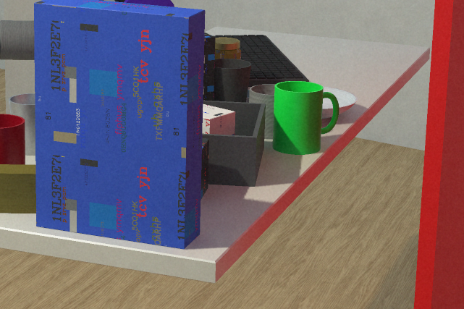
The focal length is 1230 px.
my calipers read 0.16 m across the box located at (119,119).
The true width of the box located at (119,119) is 0.16 m.
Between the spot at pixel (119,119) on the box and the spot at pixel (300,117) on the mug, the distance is 0.36 m.
